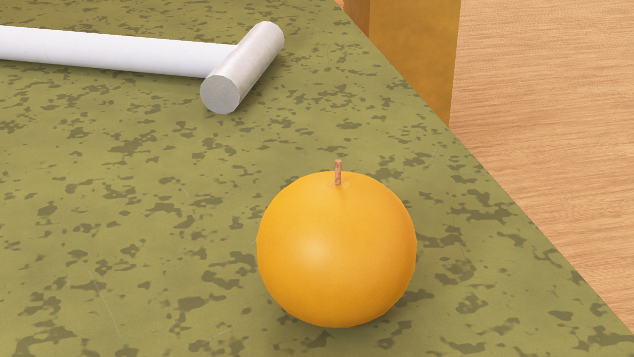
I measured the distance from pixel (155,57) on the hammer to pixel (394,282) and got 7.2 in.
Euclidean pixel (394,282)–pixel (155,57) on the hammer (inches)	7.2
